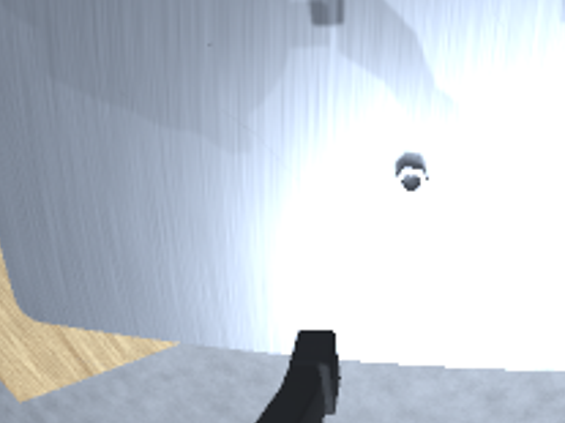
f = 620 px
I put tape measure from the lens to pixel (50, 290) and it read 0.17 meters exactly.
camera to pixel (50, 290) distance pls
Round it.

0.17 meters

